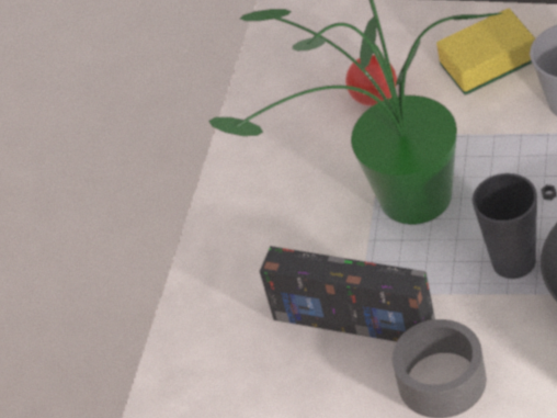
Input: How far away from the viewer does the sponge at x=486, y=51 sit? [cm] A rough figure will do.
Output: 256cm
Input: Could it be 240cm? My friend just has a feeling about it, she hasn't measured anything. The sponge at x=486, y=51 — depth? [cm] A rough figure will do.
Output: 256cm
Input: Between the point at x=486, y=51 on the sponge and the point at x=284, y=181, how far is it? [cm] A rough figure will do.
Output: 29cm
